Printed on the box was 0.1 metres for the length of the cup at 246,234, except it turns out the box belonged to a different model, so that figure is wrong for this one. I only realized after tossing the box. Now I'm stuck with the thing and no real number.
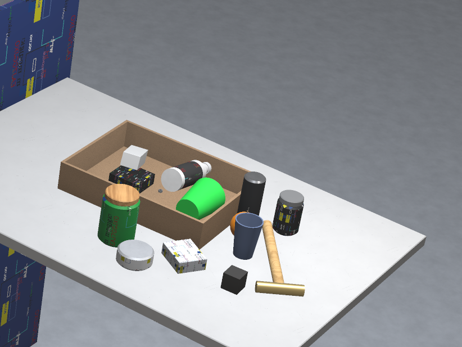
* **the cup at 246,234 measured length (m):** 0.11
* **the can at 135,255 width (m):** 0.08
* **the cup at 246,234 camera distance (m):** 3.76
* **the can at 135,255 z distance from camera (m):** 3.69
